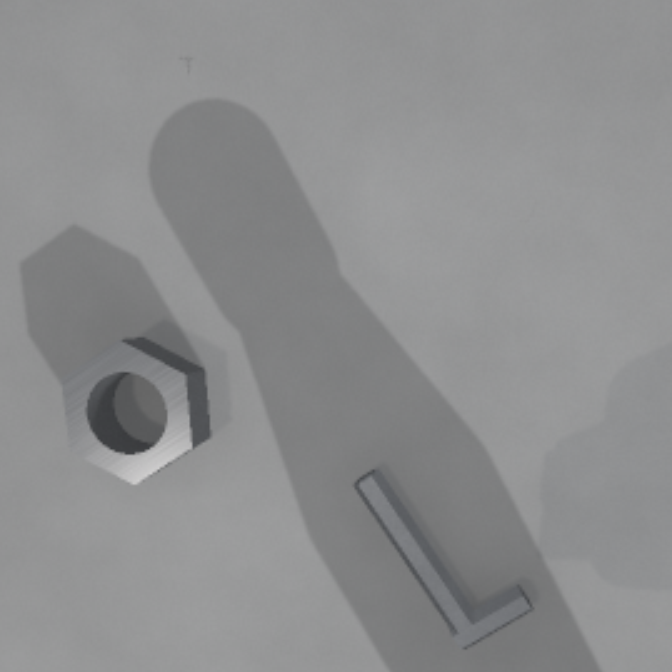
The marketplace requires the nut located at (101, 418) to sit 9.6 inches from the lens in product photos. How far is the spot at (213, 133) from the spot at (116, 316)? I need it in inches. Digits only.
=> 2.1
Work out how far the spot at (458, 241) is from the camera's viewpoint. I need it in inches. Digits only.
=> 8.3
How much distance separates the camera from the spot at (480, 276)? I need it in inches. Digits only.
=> 8.2
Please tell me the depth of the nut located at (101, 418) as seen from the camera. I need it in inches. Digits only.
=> 8.4
